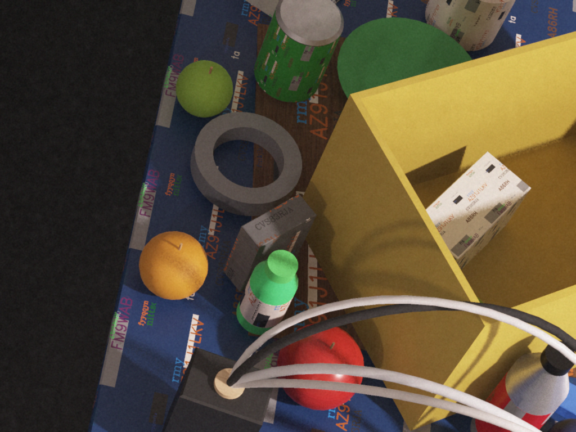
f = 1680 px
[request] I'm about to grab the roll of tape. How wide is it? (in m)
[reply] 0.11 meters.
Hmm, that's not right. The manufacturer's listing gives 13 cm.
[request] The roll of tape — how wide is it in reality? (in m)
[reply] 0.13 meters.
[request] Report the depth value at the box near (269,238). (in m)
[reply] 1.87 meters.
